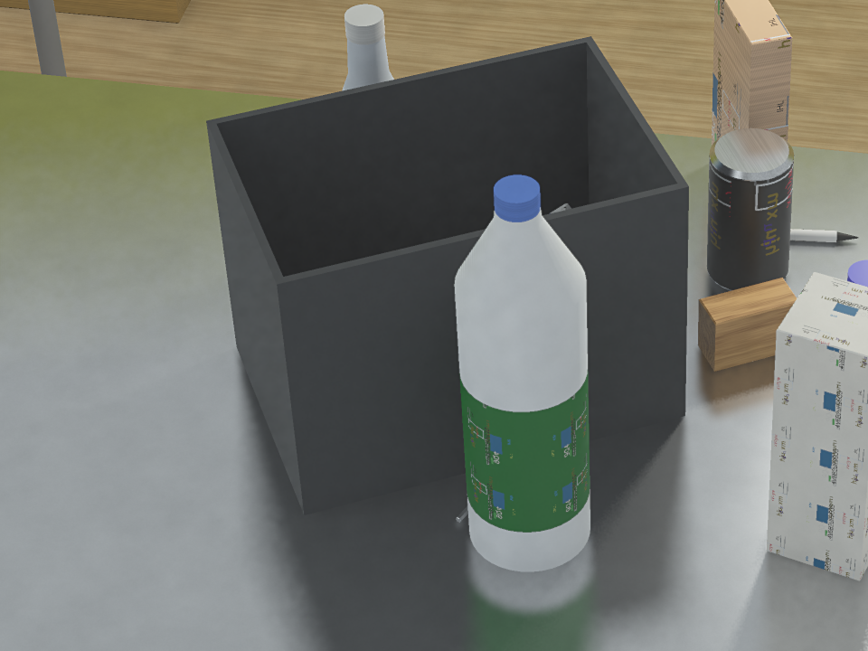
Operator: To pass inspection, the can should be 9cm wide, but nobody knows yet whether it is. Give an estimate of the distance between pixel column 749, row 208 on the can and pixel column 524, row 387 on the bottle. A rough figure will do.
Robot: 36cm
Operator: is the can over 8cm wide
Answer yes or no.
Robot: No
